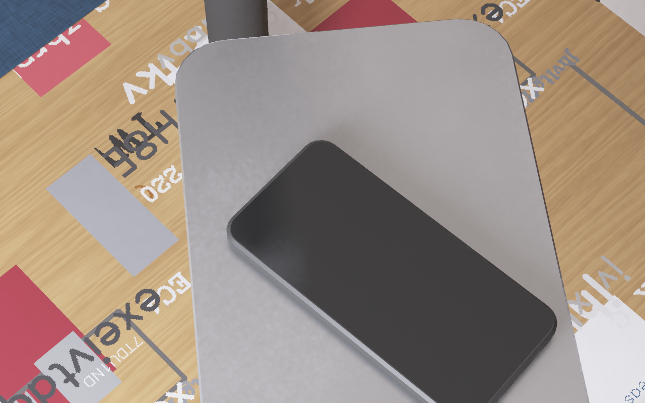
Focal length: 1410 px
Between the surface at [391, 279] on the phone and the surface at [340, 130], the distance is 0.085 metres.
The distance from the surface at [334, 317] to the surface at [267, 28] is 0.337 metres.
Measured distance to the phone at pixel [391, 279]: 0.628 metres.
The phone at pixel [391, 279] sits 0.628 metres from the camera.
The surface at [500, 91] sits 0.685 metres from the camera.
